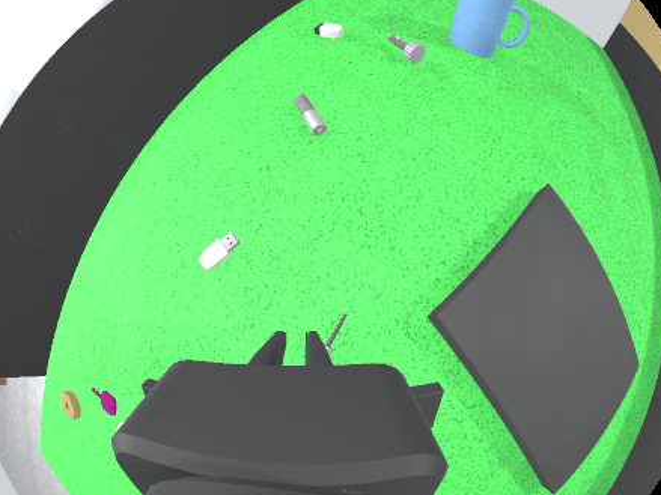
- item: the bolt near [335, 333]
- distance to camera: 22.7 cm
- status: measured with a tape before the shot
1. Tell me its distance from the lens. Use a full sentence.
The bolt near [335, 333] has a depth from the camera of 22.7 cm.
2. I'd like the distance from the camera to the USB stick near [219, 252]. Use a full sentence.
The range from the camera to the USB stick near [219, 252] is 25.2 cm.
